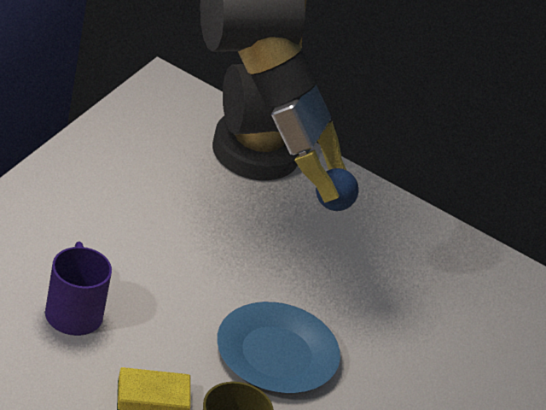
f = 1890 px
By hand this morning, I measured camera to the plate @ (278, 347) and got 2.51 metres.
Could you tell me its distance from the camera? 2.51 metres
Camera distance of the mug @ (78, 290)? 2.41 metres
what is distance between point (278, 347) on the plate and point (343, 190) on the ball 0.23 metres
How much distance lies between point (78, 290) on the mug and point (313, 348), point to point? 0.33 metres
